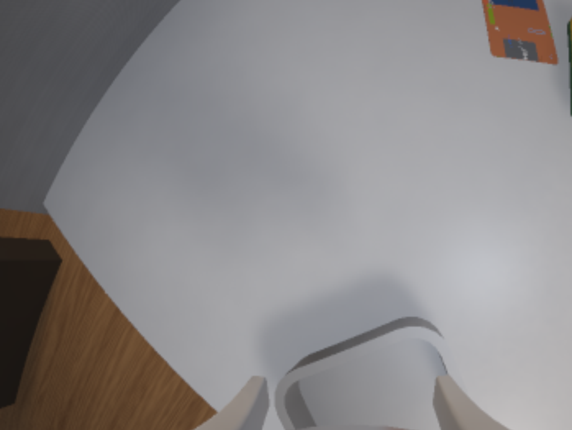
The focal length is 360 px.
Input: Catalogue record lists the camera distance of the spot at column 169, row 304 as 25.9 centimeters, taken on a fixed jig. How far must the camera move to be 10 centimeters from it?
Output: 15.9 centimeters.
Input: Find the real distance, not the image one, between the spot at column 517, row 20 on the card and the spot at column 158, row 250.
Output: Roughly 32.5 centimeters.
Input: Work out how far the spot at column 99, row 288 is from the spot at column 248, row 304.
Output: Roughly 105.4 centimeters.
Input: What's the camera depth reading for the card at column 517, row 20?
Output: Roughly 21 centimeters.
